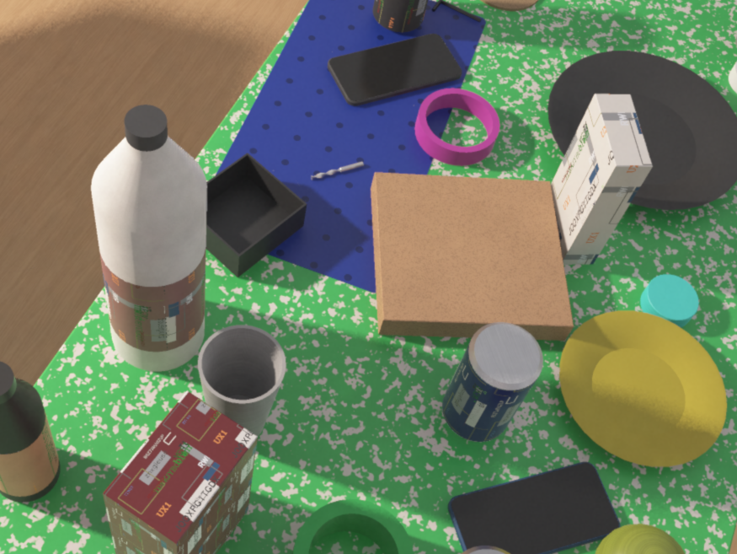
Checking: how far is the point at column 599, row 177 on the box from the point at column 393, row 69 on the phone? 31.7 cm
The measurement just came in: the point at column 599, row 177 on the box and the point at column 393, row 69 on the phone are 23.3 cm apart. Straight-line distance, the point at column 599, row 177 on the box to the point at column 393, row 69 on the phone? 23.3 cm
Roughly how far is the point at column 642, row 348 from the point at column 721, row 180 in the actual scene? 18 cm
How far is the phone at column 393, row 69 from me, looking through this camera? 89 cm
